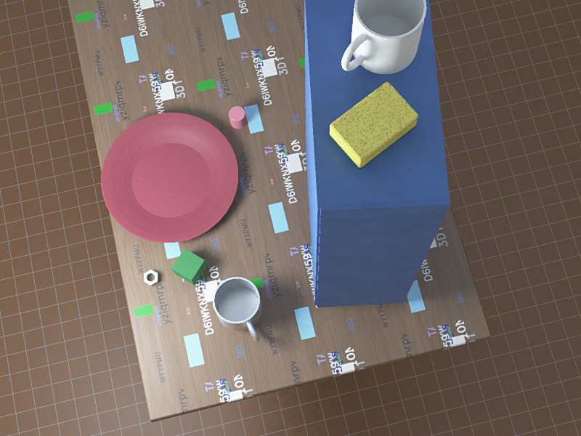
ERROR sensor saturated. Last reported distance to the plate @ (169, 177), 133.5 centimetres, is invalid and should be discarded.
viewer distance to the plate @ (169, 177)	184.1 centimetres
